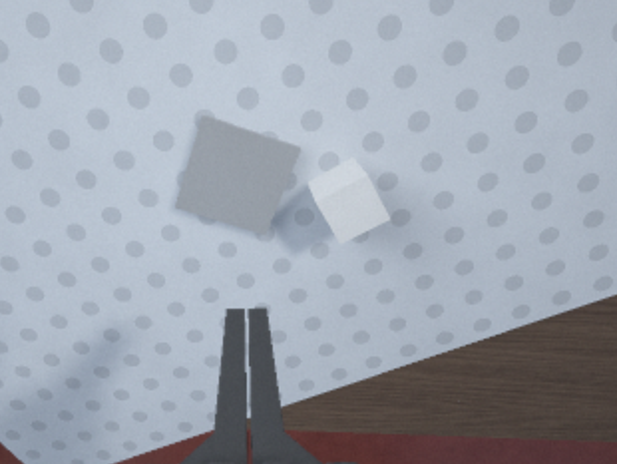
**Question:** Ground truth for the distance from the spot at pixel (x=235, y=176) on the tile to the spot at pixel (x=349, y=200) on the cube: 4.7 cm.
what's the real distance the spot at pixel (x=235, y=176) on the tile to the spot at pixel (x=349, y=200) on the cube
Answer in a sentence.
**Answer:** As the crow flies, the spot at pixel (x=235, y=176) on the tile to the spot at pixel (x=349, y=200) on the cube is 4.7 cm.

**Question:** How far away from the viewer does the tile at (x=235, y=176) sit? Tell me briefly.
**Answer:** The tile at (x=235, y=176) sits 16.2 cm from the camera.

